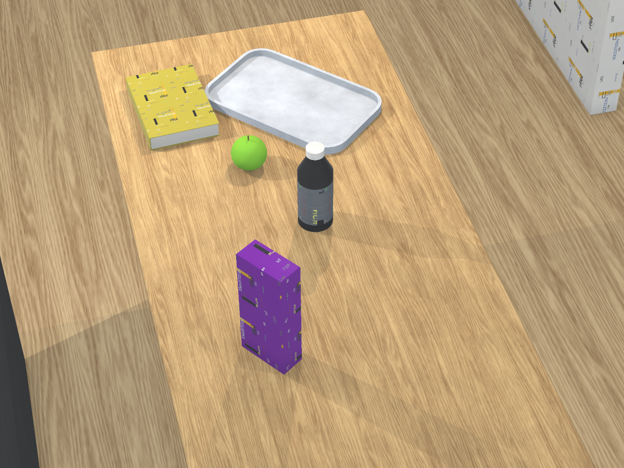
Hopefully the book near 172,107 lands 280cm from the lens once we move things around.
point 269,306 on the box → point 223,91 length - 68cm
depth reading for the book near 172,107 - 237cm
